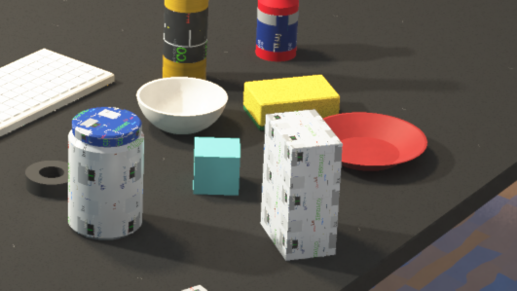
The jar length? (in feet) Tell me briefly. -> Looks like 0.5ft.
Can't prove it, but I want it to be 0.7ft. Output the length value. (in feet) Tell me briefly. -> Roughly 0.5ft at its longest.
